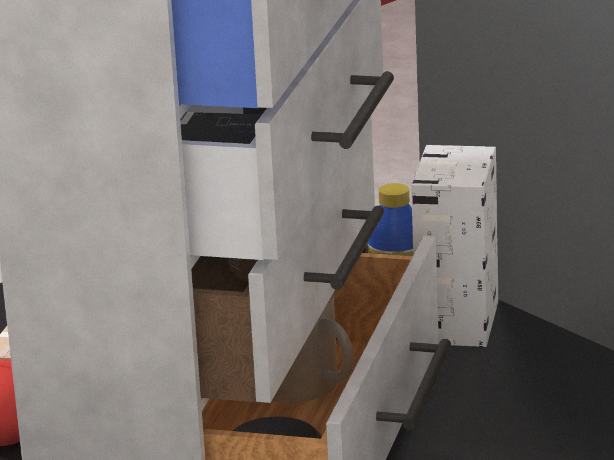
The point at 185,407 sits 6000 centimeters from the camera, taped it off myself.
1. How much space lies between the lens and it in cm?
That 6000 centimeters doesn't fit this picture. I'd estimate 187 centimeters.
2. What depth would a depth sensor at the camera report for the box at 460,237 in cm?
220 centimeters.
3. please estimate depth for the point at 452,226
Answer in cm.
220 centimeters.
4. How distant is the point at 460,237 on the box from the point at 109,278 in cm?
47 centimeters.
